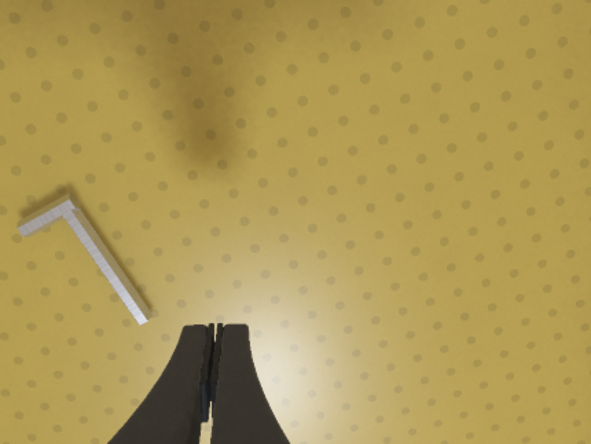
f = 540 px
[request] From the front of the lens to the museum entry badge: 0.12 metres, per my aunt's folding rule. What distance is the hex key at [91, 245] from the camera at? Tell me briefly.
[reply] The depth is 0.178 metres.
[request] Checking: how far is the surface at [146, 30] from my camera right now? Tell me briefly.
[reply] Close to 0.164 metres.
